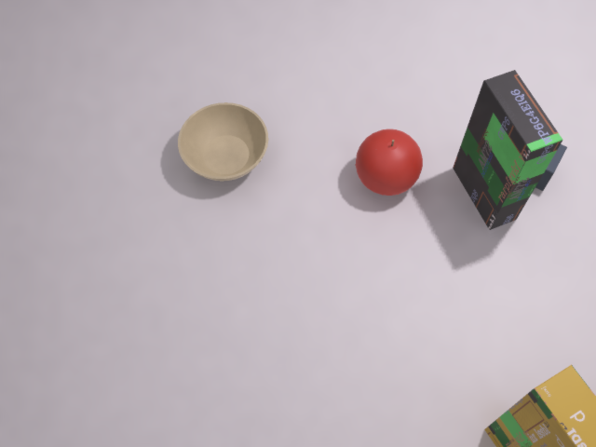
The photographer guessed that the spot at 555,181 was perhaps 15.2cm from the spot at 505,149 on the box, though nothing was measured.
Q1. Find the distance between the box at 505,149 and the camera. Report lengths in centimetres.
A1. 72.5

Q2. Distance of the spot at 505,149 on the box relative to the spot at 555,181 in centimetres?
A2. 17.3

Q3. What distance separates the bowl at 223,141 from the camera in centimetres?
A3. 89

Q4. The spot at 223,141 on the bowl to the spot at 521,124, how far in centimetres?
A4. 37.2

